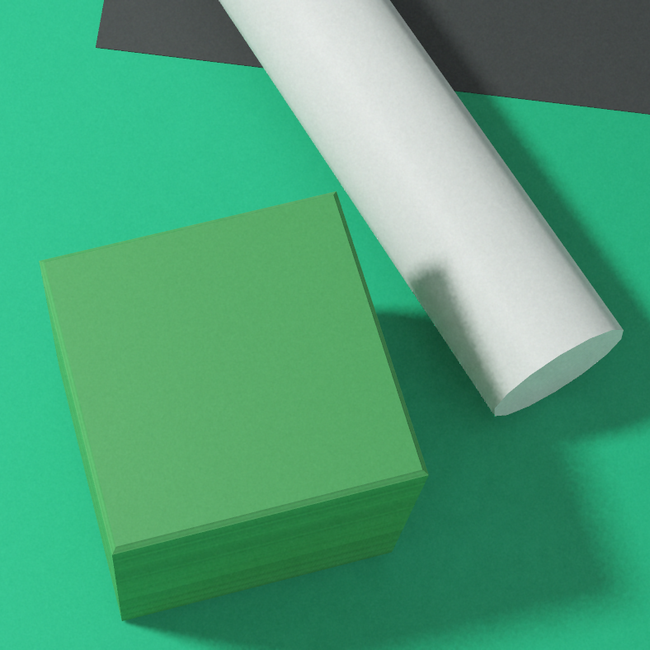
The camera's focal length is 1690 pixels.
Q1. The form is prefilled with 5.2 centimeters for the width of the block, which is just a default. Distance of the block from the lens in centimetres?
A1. The z-distance from the camera to the block is 23.9 centimeters.

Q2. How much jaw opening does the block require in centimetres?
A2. The span of the block from edge to edge is 4.6 centimeters.

